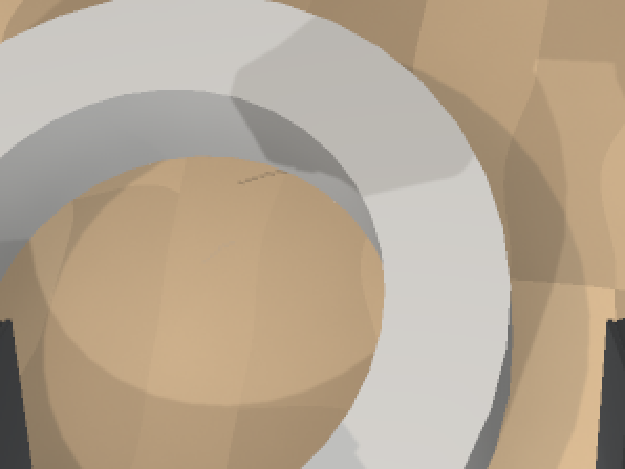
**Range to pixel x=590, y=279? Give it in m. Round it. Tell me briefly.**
Its depth is about 0.22 meters.

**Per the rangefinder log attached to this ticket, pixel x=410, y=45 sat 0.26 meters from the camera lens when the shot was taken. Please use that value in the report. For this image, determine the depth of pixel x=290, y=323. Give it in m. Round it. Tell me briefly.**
0.24 meters.

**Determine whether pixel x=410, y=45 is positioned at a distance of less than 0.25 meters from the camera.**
No

